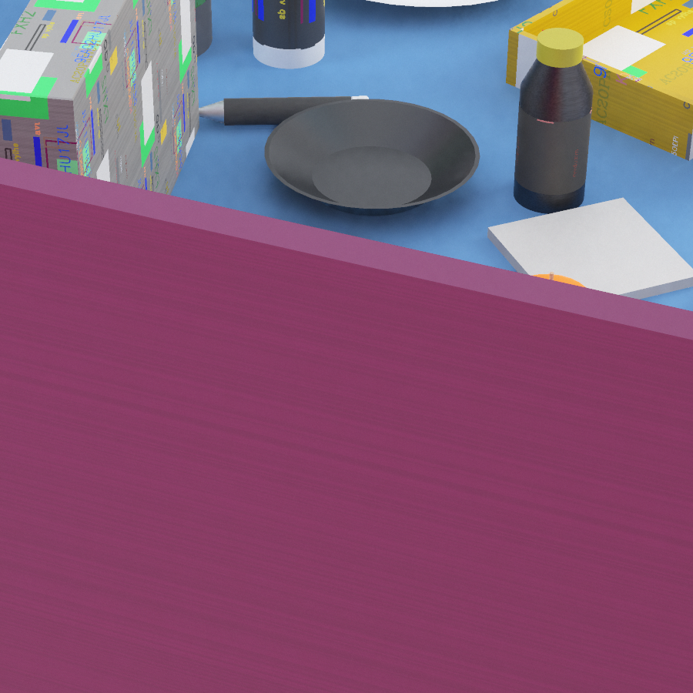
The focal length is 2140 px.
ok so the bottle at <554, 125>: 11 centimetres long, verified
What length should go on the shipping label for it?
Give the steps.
Real span = 11.0 cm (from the question)
No estimate is needed, so the answer is 11.0 cm.
